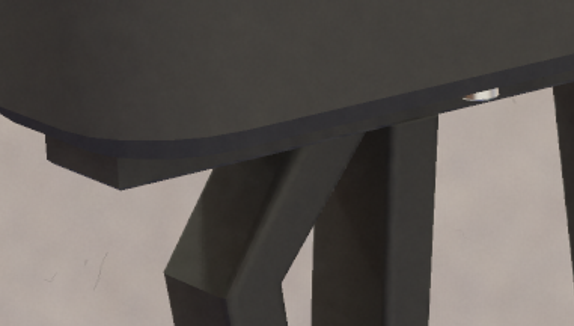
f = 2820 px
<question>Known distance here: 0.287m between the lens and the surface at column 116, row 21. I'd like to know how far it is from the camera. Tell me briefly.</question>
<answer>Seen from the camera, the surface at column 116, row 21 lies at a depth of 0.287m.</answer>
